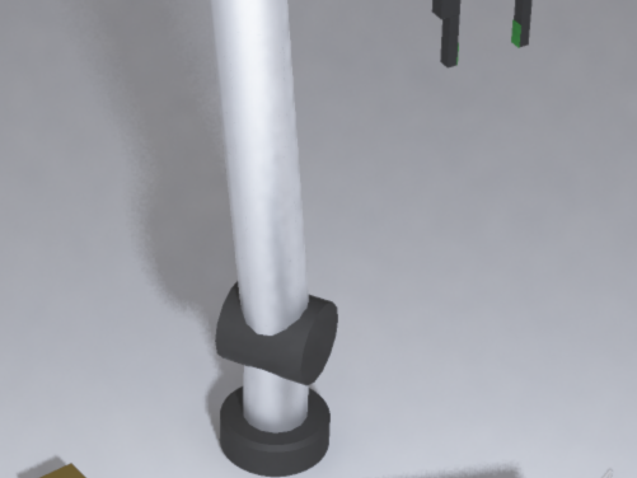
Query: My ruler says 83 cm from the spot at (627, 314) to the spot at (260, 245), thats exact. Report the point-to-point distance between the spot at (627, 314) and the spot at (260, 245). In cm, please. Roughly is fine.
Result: 83
